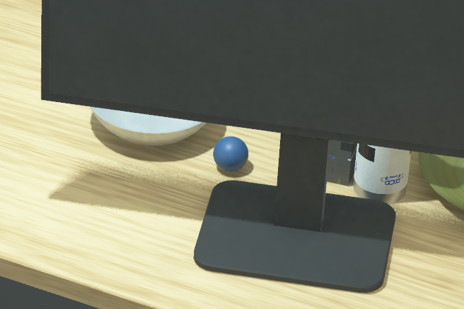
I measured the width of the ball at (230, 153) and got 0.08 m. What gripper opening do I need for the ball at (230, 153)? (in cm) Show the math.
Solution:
True span ≈ 8.0 cm (as stated)
No estimate is needed, so the answer is 8.0 cm.
